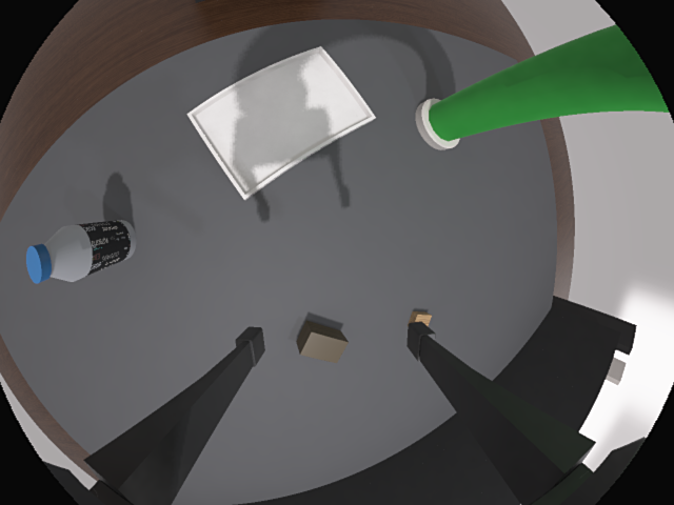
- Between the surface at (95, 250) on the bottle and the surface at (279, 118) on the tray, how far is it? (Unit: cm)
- The distance is about 25.7 cm.
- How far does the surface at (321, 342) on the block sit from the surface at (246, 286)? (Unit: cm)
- Around 11.9 cm, point to point.
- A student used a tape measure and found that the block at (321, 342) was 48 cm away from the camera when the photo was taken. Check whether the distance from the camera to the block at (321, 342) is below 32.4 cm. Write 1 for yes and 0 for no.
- 0
